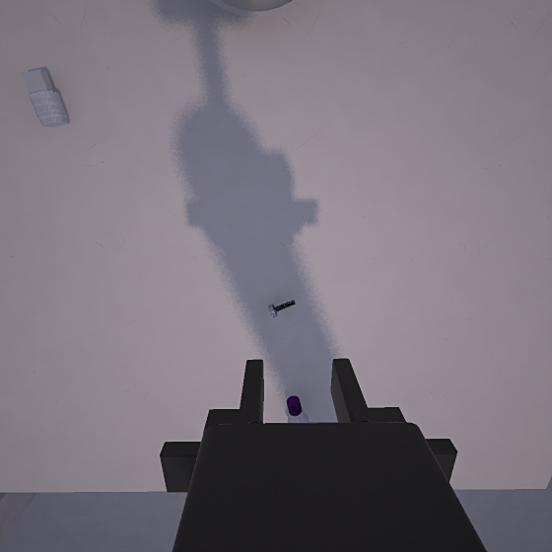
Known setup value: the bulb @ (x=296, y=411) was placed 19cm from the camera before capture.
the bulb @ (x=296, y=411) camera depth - 19cm
